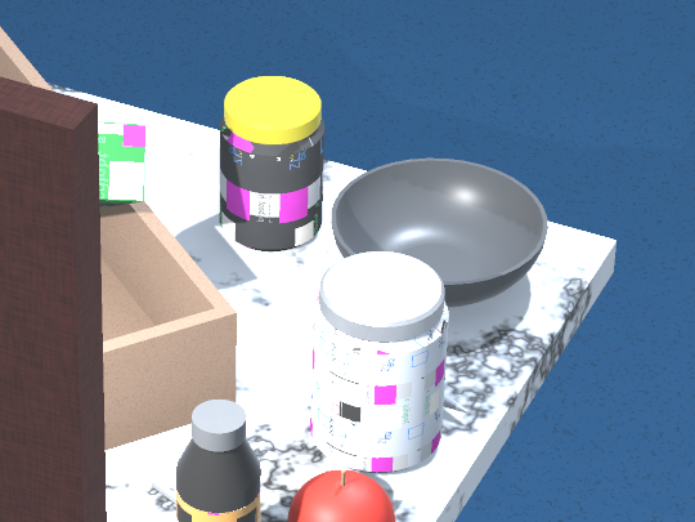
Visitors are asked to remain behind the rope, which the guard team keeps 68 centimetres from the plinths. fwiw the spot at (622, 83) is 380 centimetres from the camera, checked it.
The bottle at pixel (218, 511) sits 176 centimetres from the camera.
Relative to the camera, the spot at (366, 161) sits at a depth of 365 centimetres.
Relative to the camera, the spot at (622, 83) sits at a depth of 380 centimetres.
